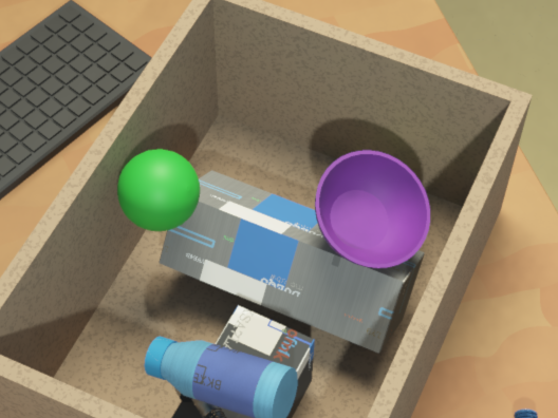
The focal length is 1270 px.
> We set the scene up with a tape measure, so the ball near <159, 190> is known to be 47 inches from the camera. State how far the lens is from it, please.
47 inches
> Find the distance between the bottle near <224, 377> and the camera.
42.8 inches
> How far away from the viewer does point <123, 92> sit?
58.2 inches
